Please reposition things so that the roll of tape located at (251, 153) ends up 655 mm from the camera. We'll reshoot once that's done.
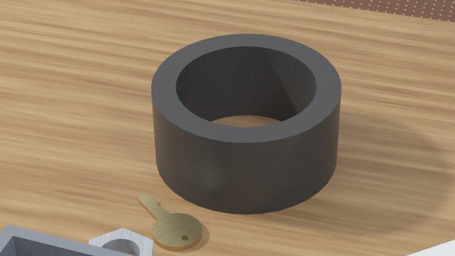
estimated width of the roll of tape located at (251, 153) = 98 mm.
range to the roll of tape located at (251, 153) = 573 mm.
